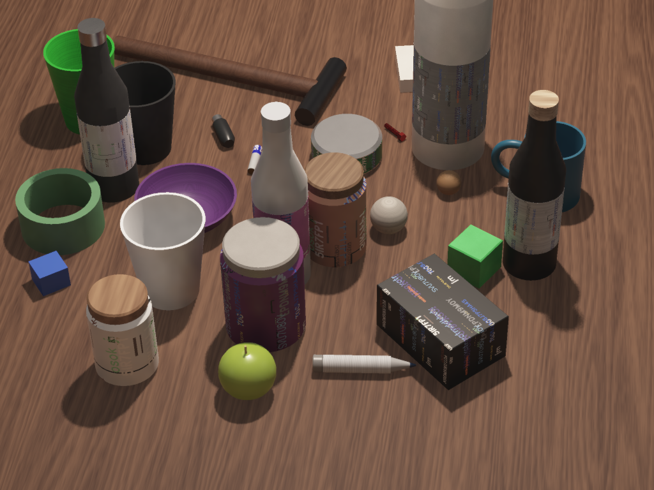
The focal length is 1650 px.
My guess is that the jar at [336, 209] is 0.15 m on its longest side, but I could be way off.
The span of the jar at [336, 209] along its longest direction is 0.13 m.
